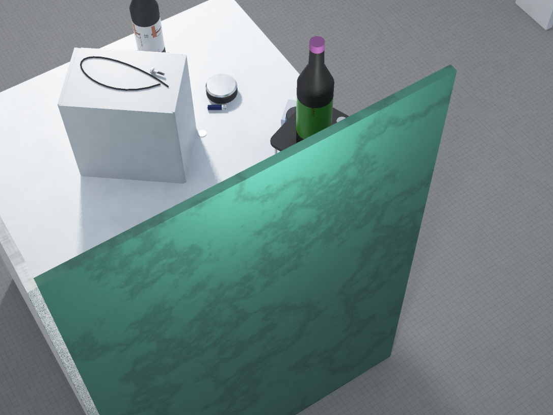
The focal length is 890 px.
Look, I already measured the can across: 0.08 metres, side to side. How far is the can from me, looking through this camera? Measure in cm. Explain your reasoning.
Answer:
Physical size = 8.0 cm (given)
Edge pixels: (206, 88), (237, 88)
Size in the image = 237 - 206 = 31 px
Distance from the camera = focal length · physical size / size in the image = 890 · 8.0 / 31 = 229.7 cm
